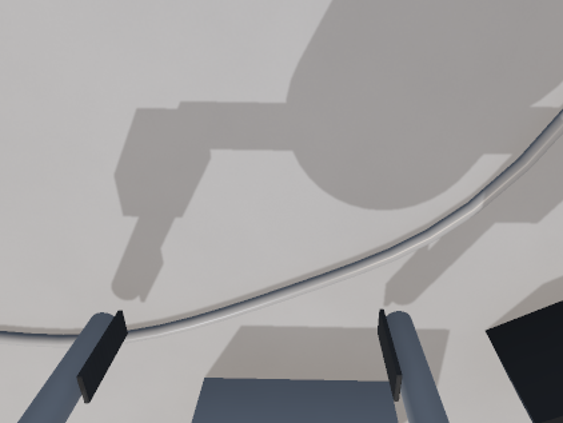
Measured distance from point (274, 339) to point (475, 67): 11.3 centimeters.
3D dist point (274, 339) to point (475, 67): 11.3 centimeters
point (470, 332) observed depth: 14.5 centimeters
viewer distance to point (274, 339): 15.2 centimeters
